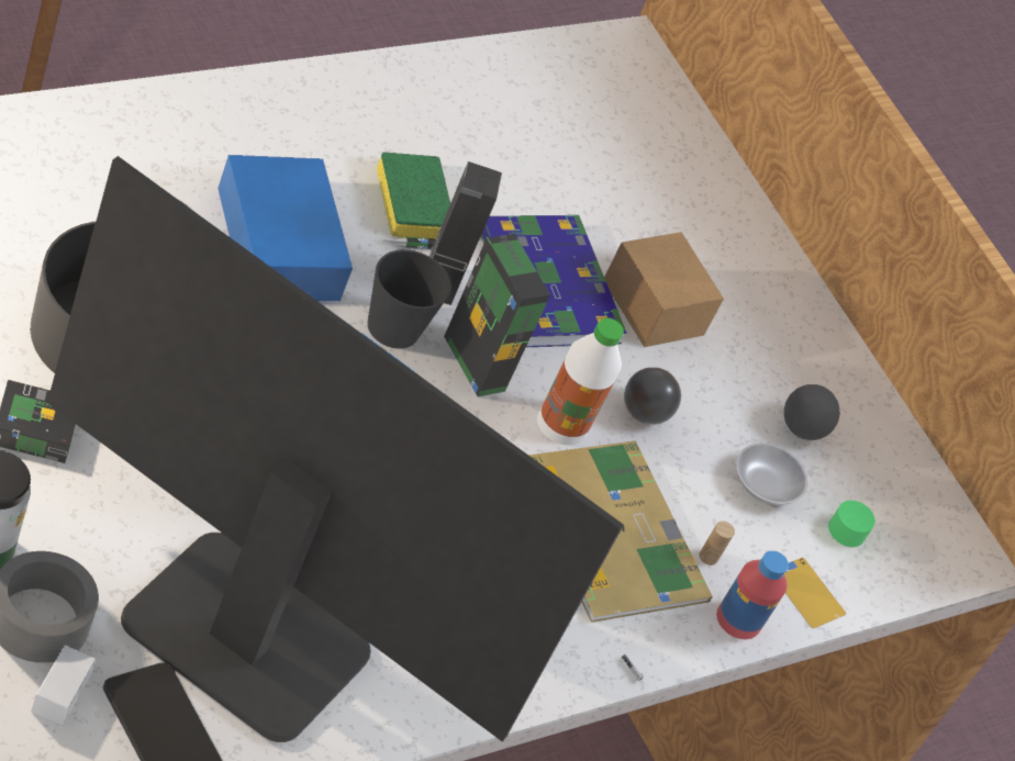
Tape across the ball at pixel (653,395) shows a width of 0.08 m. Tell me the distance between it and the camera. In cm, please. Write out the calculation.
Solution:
Actual span ≈ 8.0 cm (your figure)
Edge pixels: (632, 415), (672, 376)
Span in the image = √((672 - 632)² + (415 - 376)²) = 56 px
Focal length ≈ 2660 px
Depth = focal length × actual span / span in the image = 2660 × 8.0 / 56 = 380.0 cm
